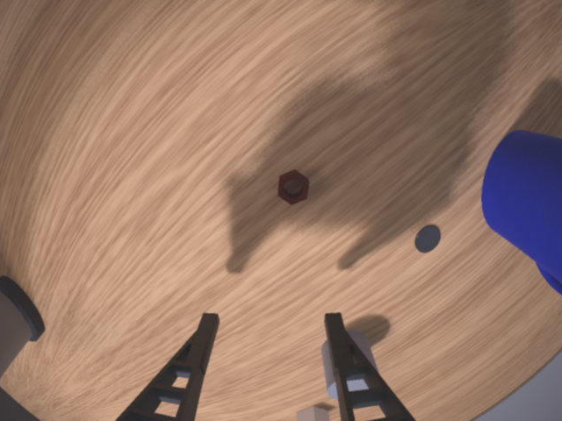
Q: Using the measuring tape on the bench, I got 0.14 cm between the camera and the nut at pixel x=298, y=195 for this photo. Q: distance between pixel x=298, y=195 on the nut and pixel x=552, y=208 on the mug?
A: ~0.145 metres
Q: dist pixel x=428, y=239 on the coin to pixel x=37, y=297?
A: ~0.374 metres
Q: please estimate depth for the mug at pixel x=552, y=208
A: ~0.085 metres
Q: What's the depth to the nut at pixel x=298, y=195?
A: I think there's been a mix-up: it looks like 0.145 metres, not 0.14 cm.
